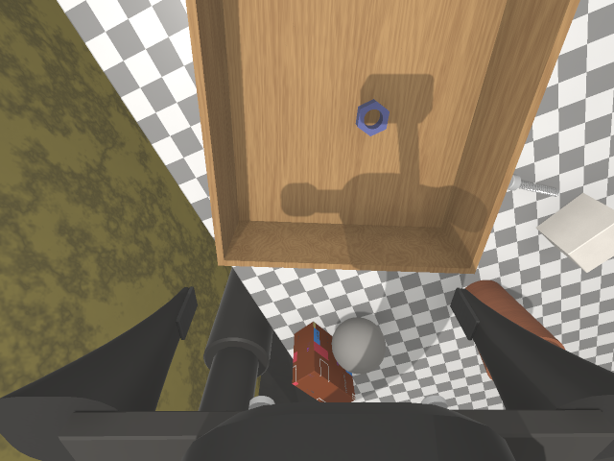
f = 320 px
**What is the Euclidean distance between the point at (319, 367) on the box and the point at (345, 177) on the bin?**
220 millimeters

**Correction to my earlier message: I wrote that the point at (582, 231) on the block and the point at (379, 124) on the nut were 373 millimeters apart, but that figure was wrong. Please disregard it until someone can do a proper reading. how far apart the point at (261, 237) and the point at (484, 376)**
416 millimeters

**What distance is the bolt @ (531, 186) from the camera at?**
320 millimeters

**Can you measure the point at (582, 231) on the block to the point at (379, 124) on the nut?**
225 millimeters

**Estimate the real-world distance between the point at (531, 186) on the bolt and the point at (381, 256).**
170 millimeters

